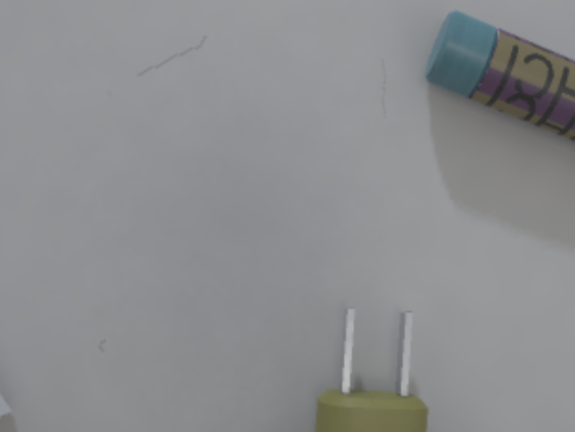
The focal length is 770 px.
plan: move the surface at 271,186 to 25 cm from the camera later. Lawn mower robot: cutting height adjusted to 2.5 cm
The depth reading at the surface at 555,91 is 17 cm.
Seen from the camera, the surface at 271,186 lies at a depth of 18 cm.
